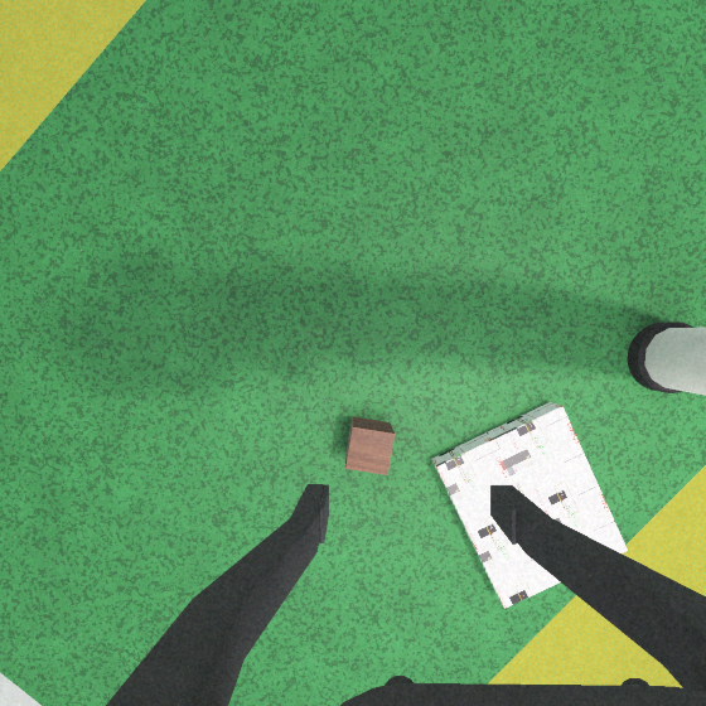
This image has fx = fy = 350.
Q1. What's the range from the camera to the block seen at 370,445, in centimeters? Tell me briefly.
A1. 41.1 cm, roughly.

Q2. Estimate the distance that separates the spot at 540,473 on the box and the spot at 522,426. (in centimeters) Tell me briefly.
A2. About 6.4 cm.

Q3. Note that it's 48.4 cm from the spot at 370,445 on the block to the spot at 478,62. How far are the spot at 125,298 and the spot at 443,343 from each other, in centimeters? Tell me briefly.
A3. I get 40.8 cm.

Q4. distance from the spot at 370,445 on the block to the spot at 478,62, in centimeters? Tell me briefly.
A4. According to the information above, 48.4 cm.

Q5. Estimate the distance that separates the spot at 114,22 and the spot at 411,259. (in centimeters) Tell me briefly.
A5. 127.8 cm

